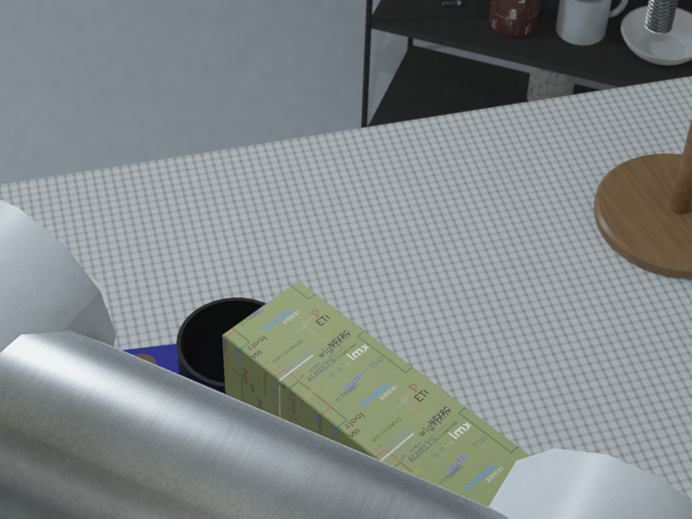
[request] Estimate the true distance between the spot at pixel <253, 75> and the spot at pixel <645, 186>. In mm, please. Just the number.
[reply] 1500
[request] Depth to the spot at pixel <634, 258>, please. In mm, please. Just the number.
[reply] 1287
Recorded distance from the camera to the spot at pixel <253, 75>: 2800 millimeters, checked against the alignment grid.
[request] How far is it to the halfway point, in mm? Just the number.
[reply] 1400
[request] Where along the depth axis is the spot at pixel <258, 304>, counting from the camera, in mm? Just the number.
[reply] 1130
